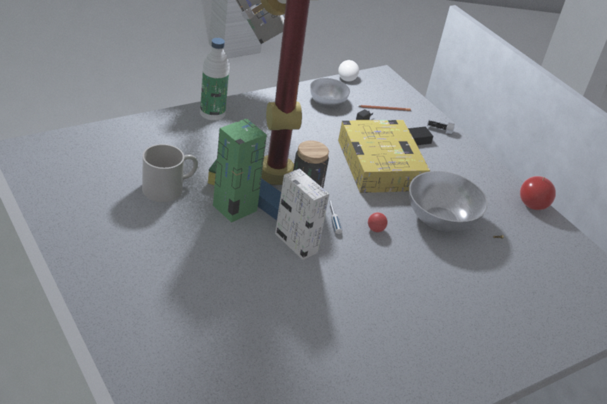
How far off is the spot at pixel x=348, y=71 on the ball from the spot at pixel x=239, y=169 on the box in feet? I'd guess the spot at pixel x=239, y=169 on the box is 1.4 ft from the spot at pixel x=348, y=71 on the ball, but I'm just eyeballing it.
2.2 ft
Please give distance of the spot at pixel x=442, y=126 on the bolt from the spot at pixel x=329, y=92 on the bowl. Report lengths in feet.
1 ft
